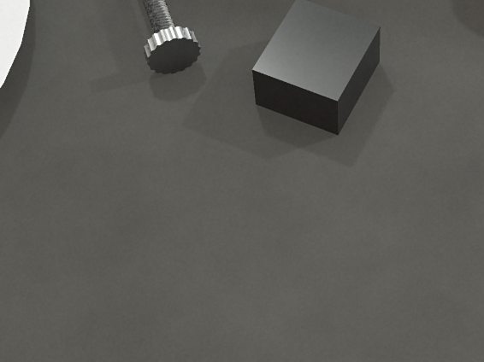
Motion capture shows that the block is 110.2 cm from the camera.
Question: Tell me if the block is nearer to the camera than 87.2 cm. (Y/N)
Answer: N

